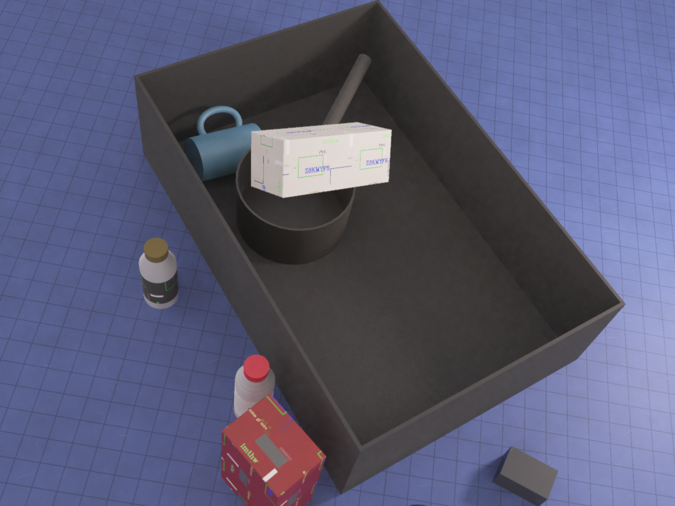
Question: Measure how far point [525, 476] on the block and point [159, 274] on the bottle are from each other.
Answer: About 535 millimetres

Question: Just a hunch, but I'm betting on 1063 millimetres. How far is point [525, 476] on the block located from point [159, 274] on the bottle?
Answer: About 535 millimetres

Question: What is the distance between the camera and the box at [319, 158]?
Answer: About 1049 millimetres

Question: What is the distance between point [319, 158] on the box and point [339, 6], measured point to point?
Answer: About 564 millimetres

